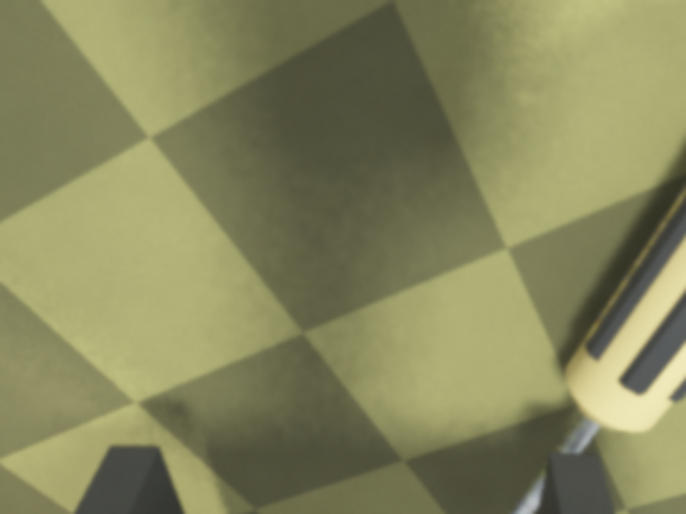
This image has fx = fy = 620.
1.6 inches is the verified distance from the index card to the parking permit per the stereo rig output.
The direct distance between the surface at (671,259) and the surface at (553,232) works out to 0.7 inches.
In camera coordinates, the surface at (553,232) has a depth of 3.4 inches.
